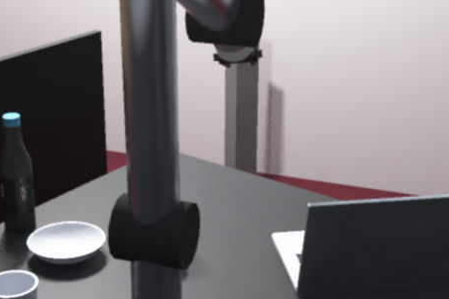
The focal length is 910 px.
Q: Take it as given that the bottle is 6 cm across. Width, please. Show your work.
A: Actual size ~ 6.0 cm (as stated)
So the width is 6.0 cm.
